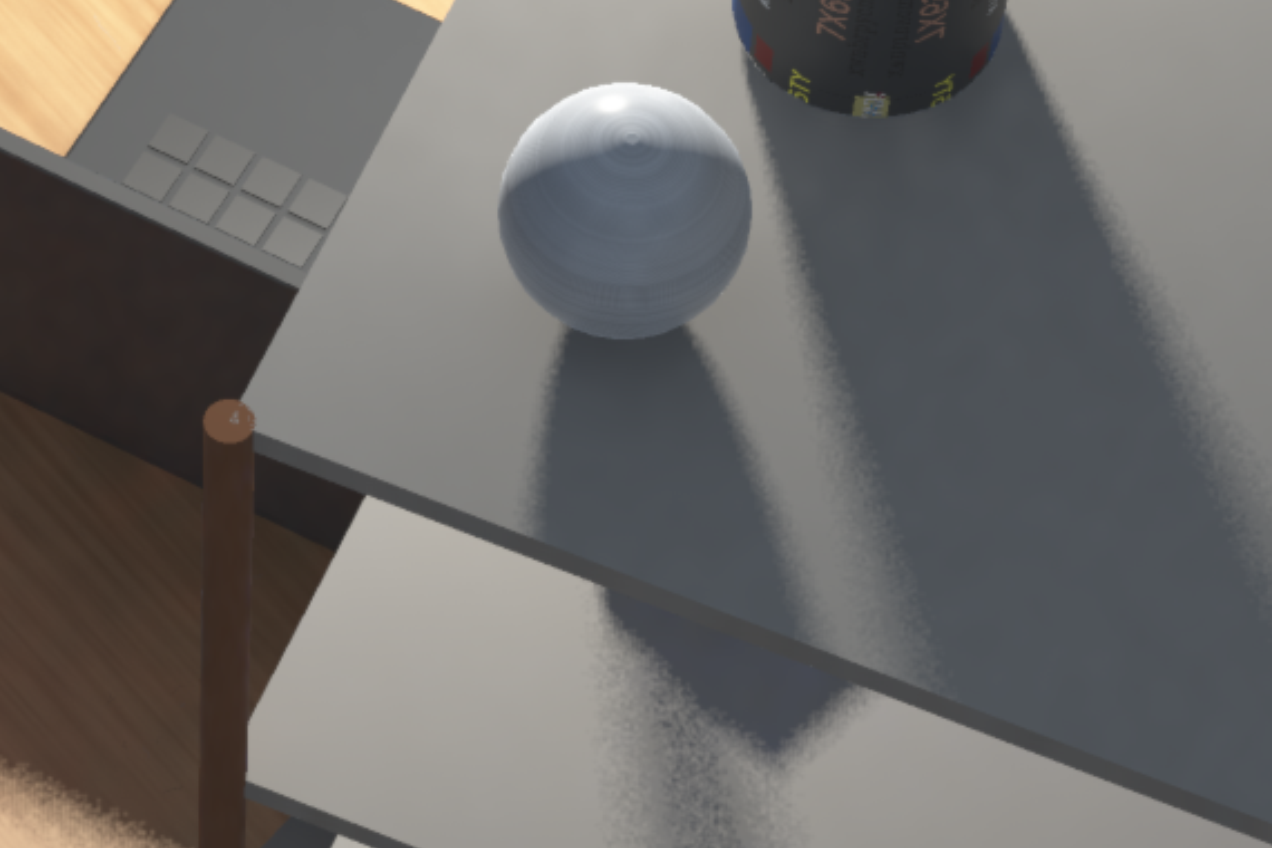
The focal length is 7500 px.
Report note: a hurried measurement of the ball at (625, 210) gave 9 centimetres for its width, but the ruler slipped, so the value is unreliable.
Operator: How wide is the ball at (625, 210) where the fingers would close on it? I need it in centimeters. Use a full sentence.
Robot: Measured across, the ball at (625, 210) comes to 7 centimetres.
